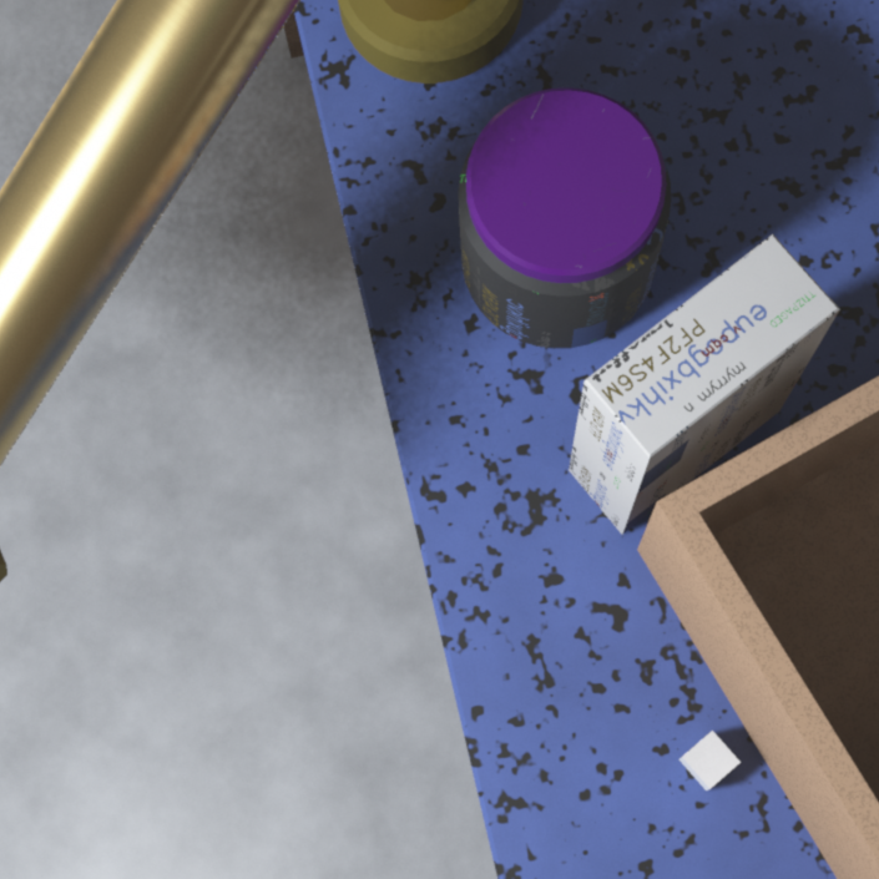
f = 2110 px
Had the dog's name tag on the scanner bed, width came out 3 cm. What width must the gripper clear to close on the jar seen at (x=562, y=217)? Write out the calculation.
Distance ≈ 86.7 cm
Edges: (459, 218), (667, 218)
Apparent size = 667 - 459 = 208 px
Physical size = distance · apparent size / focal length = 86.7 · 208 / 2110 = 8.5 cm
